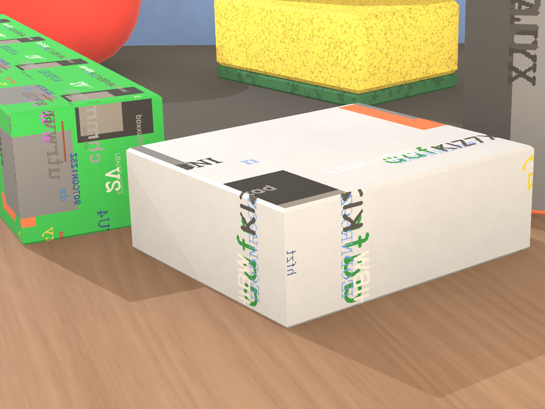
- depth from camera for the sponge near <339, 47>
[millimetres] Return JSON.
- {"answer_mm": 459}
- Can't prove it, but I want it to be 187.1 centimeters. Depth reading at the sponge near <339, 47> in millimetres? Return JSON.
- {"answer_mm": 459}
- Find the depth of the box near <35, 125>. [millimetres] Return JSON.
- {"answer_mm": 306}
